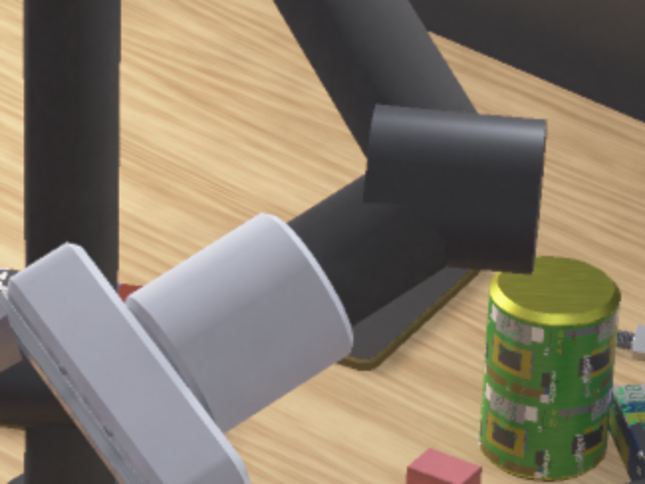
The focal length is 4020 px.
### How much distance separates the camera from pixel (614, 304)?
7.4 feet

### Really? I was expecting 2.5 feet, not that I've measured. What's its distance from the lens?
7.4 feet

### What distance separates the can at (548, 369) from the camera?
7.4 feet

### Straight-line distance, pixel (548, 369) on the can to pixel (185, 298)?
2.3 feet

